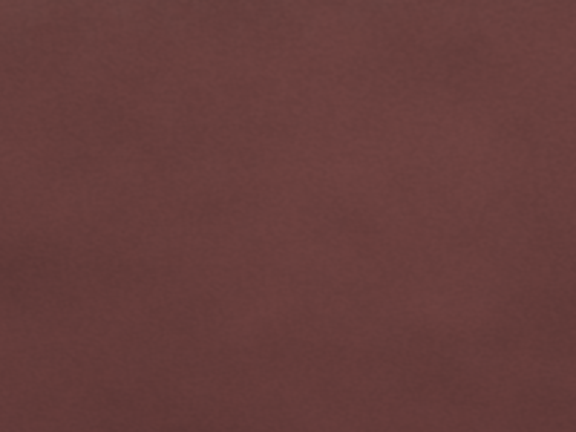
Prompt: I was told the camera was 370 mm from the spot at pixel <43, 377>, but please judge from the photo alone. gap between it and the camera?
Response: About 425 mm

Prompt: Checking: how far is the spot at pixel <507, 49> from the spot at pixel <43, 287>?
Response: About 84 mm

